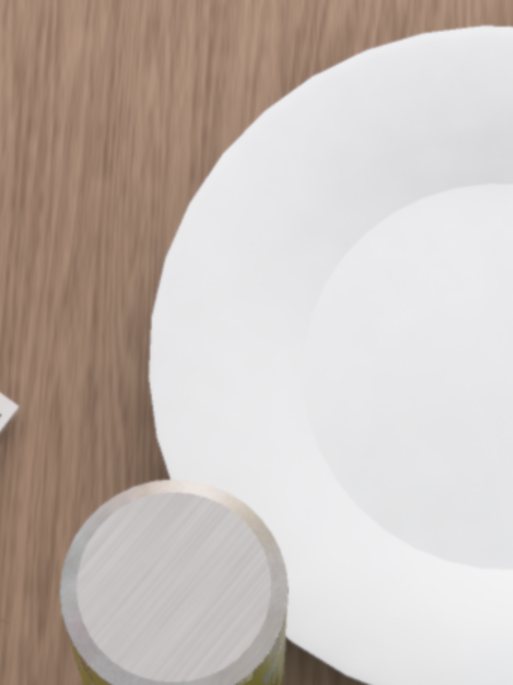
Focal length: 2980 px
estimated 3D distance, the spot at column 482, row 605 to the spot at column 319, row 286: 0.103 meters
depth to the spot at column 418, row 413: 0.835 meters
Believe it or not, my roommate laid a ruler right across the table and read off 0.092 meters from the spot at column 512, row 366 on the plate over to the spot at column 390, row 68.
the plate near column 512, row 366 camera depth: 0.84 meters
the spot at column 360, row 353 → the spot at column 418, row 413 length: 0.024 meters
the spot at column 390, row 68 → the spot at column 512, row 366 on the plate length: 0.092 meters
